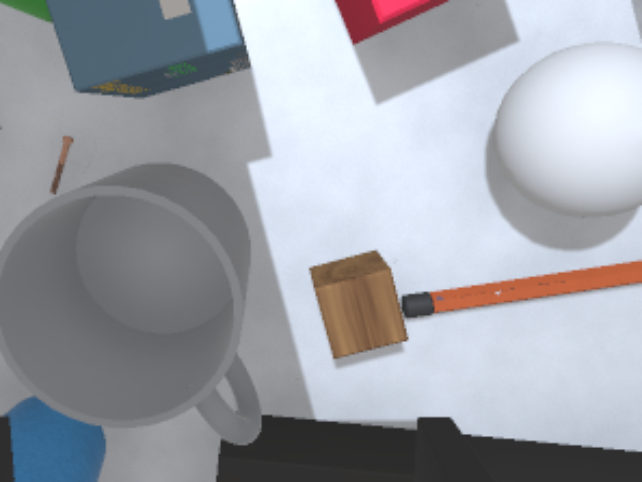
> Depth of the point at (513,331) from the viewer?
Looks like 27.1 cm.
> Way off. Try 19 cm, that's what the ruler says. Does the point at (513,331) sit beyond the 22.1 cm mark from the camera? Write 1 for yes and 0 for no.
0
